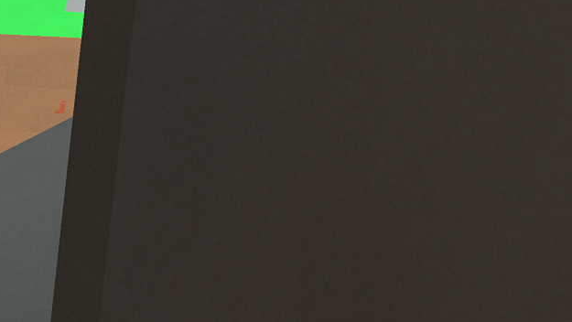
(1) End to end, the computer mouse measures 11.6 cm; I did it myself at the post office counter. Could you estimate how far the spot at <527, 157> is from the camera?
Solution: 66 cm.
